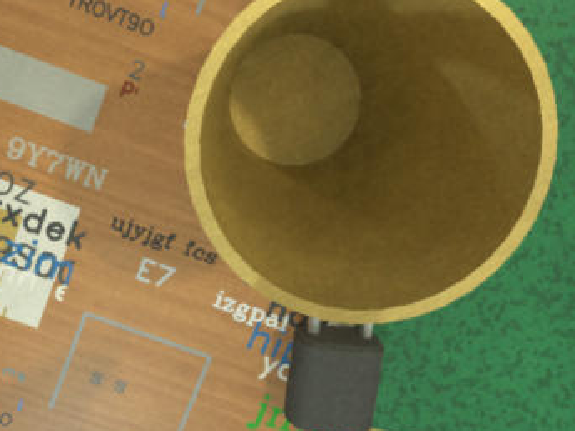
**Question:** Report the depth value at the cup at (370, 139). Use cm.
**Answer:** 23.2

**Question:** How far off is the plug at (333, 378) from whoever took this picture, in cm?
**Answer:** 25.2

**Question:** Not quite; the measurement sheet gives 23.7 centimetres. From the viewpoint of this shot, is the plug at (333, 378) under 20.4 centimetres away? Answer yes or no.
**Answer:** No

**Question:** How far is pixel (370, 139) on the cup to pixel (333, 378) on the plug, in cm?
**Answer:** 8

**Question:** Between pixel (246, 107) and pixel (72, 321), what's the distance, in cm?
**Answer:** 9.8

